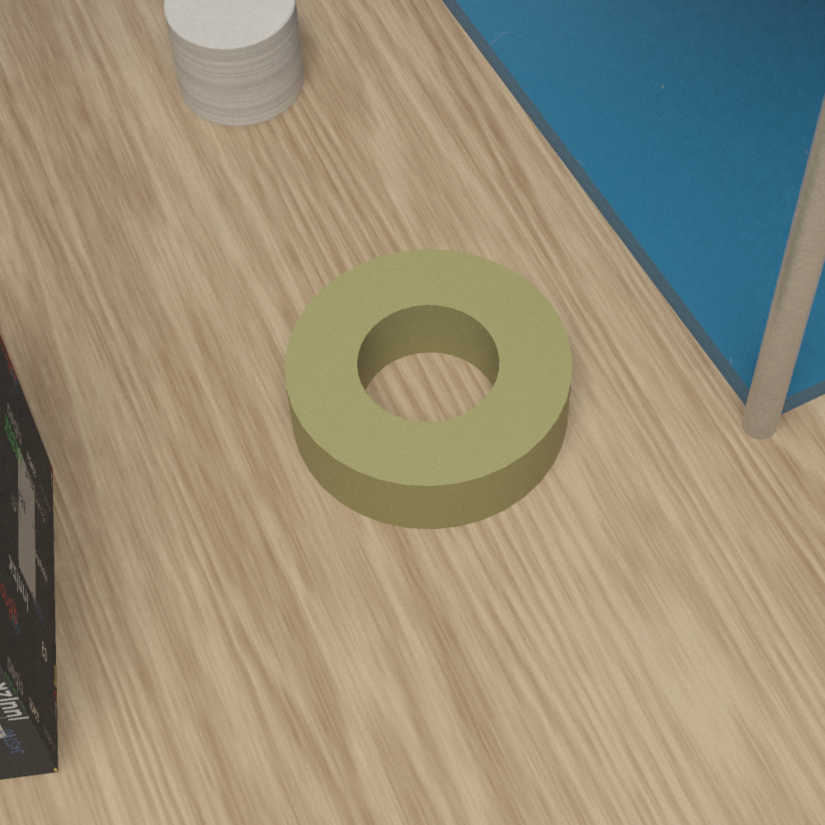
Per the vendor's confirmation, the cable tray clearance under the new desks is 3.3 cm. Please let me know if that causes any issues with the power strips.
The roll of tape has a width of 6.3 cm.
